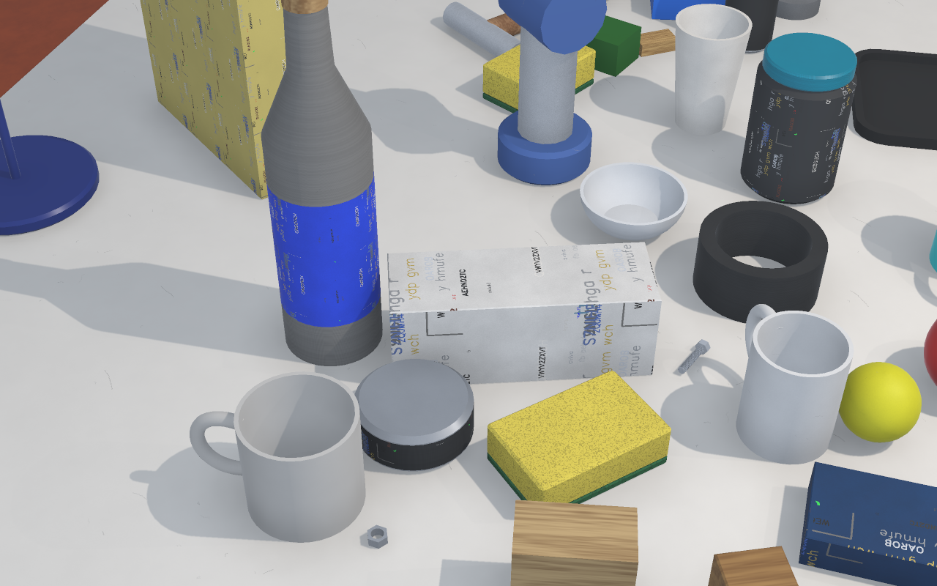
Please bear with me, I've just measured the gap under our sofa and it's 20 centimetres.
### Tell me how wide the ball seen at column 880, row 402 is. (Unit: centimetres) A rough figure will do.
5

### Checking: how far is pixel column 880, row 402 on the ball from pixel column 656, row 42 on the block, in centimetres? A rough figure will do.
56

